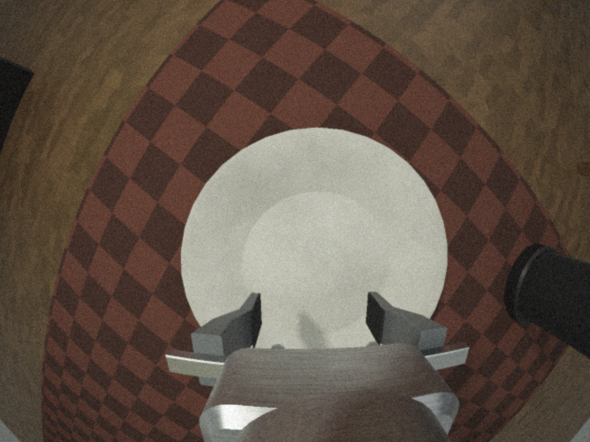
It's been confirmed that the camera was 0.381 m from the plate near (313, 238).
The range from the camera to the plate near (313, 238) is 0.381 m.
